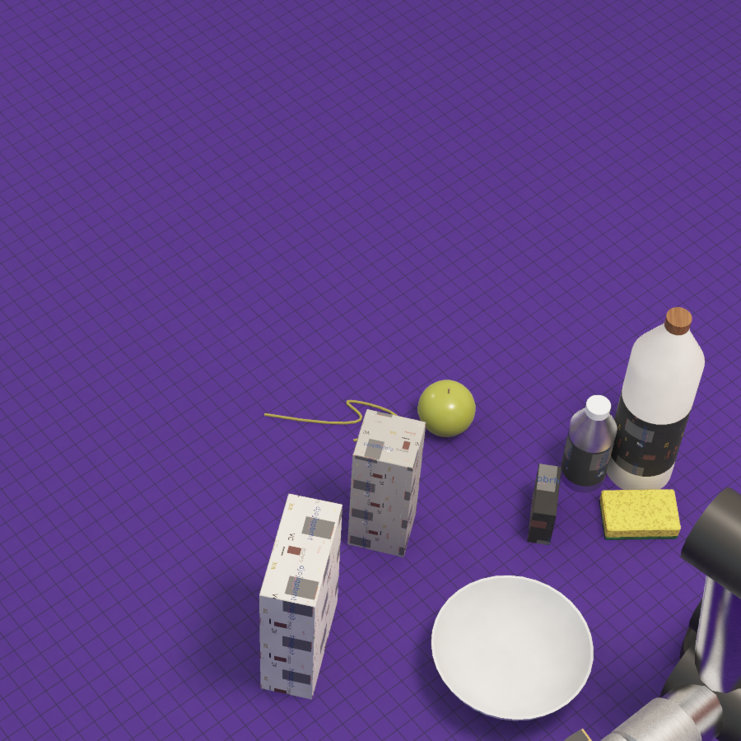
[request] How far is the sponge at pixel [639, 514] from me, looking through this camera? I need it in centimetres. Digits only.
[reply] 236
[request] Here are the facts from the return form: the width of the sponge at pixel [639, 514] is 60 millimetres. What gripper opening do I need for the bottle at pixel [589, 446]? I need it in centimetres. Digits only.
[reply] 5
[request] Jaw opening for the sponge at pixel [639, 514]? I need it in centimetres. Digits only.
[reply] 6
